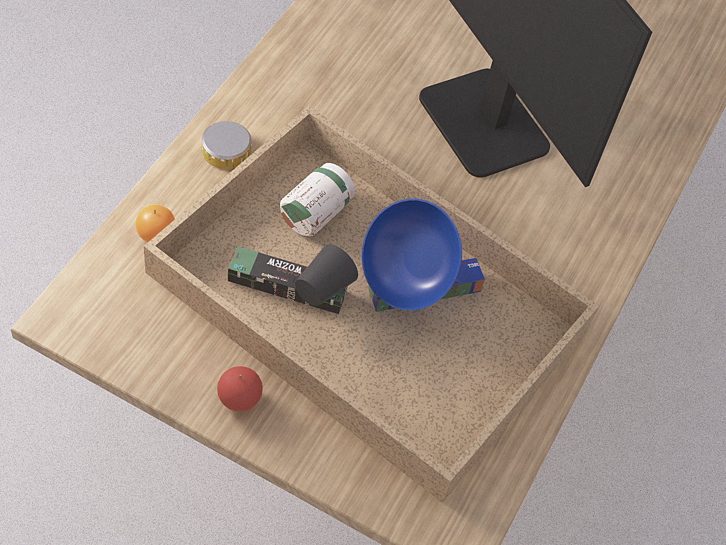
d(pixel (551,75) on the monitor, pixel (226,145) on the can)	0.56 m
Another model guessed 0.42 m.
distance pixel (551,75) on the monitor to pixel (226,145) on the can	0.56 m
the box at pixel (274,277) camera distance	1.98 m
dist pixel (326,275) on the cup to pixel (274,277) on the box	0.11 m
